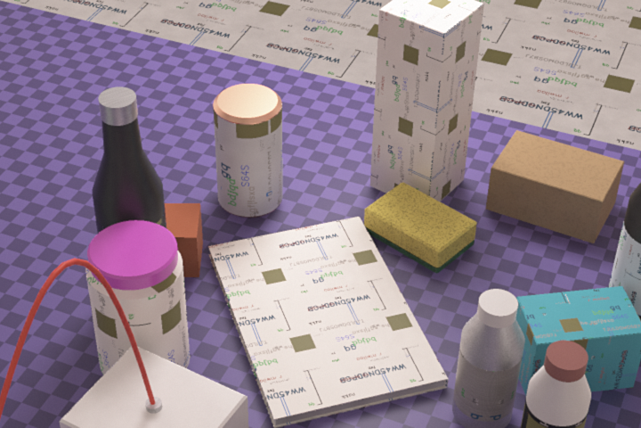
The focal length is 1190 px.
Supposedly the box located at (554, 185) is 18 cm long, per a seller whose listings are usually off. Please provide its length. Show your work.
Distance from the camera ≈ 116.3 cm
Opposite edges: (490, 168), (614, 203)
Span in pixels = √((614 − 490)² + (203 − 168)²) = 129 px
True span = distance from the camera × span in pixels / focal length = 116.3 × 129 / 1190 = 12.6 cm
